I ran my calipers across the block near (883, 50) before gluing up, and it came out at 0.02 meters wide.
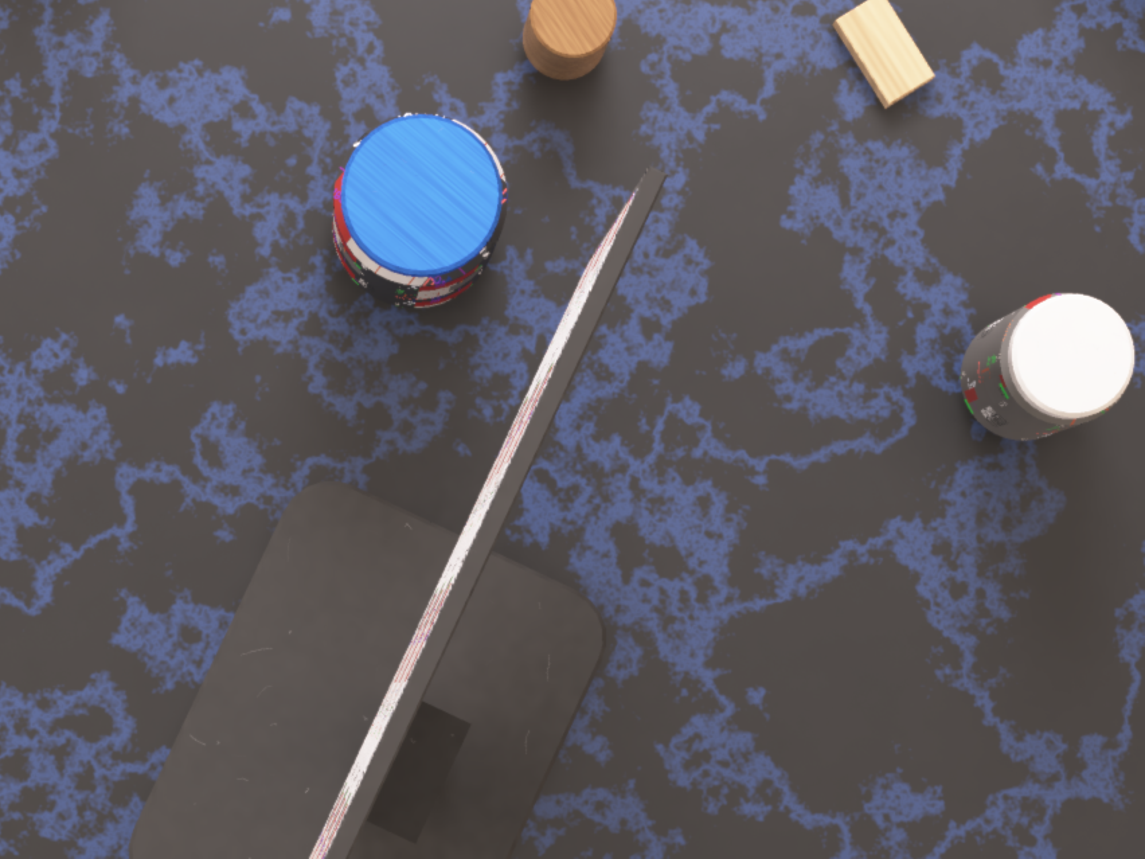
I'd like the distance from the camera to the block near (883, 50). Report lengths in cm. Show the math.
Actual size ~ 2.0 cm (your figure)
Opposite edges: (859, 65), (907, 35)
Apparent size = sqrt((907 - 859)**2 + (65 - 35)**2) = 57 px
Focal length ~ 4180 px
Distance = focal length * actual size / apparent size = 4180 * 2.0 / 57 = 146.7 cm
